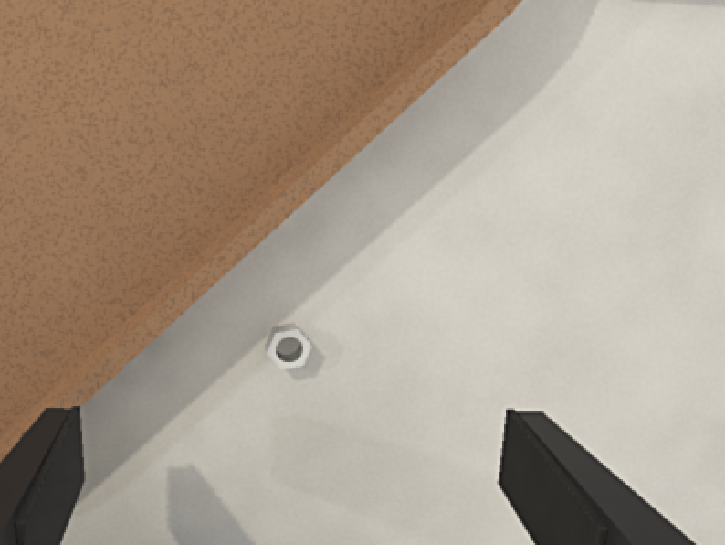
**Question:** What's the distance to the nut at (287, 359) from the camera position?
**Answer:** 17 cm.

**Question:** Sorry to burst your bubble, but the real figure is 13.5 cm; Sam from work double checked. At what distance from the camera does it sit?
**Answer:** 13.5 cm.

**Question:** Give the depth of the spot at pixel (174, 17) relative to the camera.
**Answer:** 11.4 cm.

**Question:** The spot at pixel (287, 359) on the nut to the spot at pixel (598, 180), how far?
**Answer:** 6.9 cm.

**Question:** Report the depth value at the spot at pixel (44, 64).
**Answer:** 11 cm.

